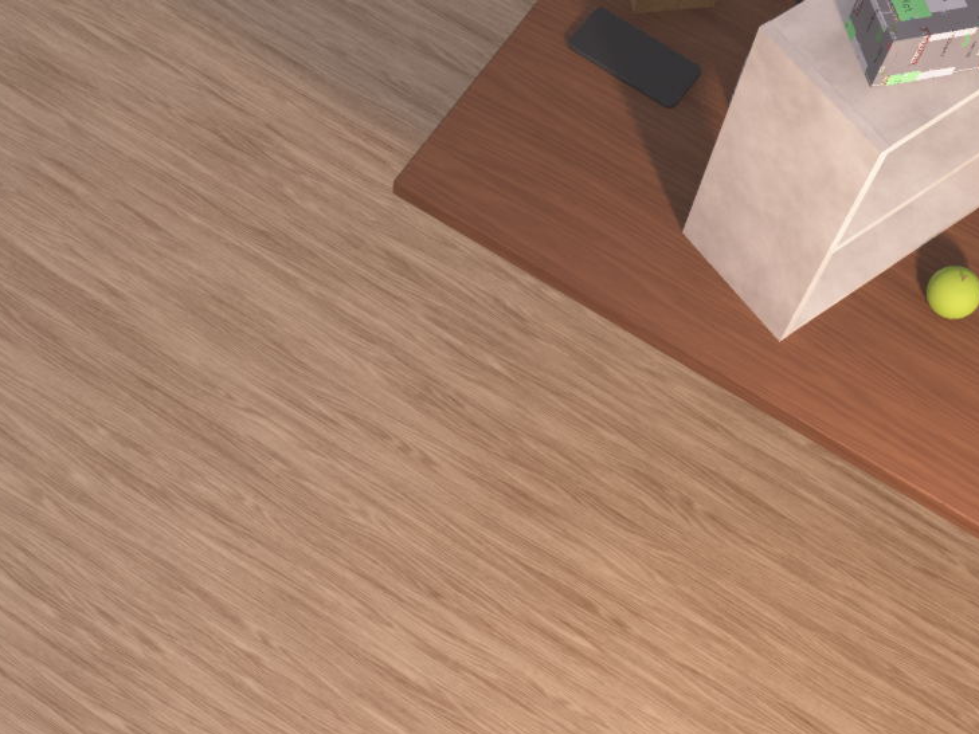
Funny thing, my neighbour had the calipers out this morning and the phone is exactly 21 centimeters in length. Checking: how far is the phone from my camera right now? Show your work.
True size ≈ 21.0 cm, as given
Endpoints: (582, 25), (687, 90)
Size in pixels = √((687 - 582)² + (90 - 25)²) = 123 px
Focal length ≈ 1670 px
Distance from the camera = focal length · true size / size in pixels = 1670 · 21.0 / 123 = 285.1 cm
